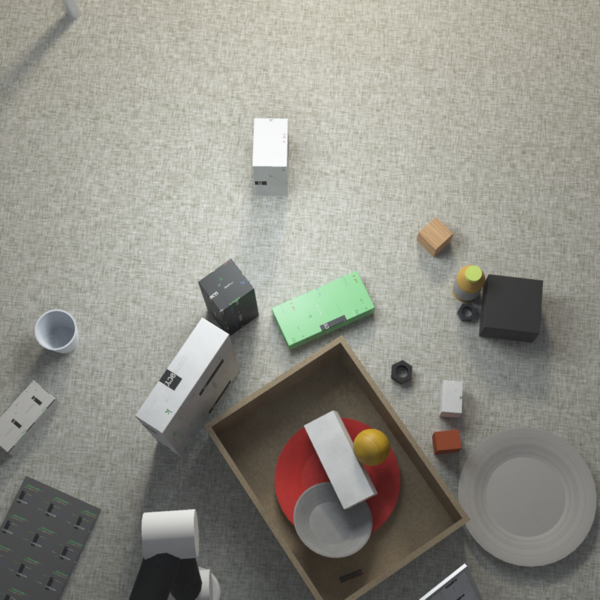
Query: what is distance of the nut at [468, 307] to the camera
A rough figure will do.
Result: approx. 2.2 m
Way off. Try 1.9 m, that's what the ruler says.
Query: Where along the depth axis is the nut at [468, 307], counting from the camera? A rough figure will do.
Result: 1.9 m
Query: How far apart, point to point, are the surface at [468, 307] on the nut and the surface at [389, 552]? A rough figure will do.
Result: approx. 0.4 m
